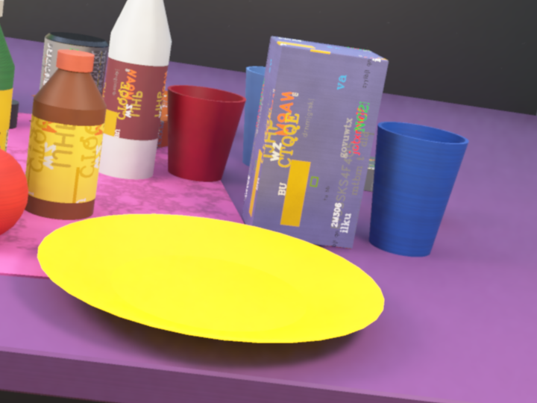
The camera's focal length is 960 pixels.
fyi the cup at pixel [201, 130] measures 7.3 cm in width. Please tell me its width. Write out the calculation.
Real size = 7.3 cm (as stated)
Answer: 7.3 cm
